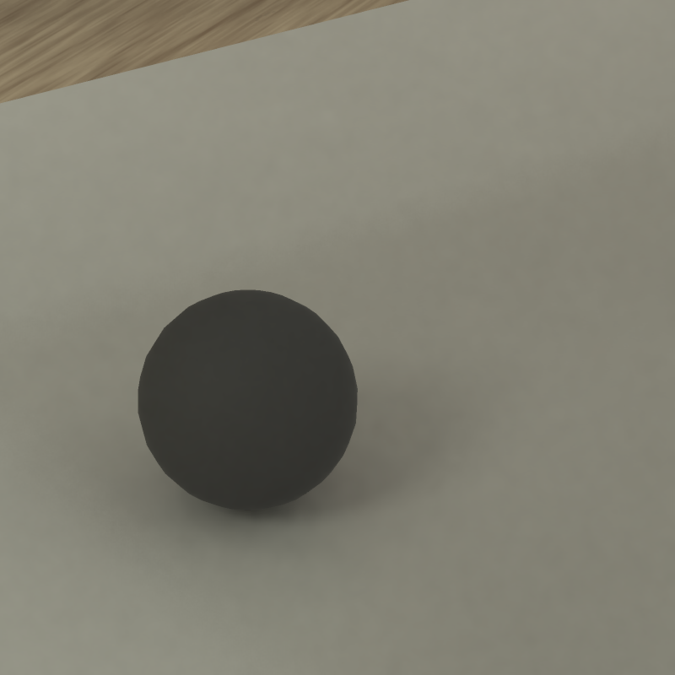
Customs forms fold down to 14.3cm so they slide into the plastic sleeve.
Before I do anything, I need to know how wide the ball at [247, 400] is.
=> about 3.9cm
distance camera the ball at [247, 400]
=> about 45.1cm
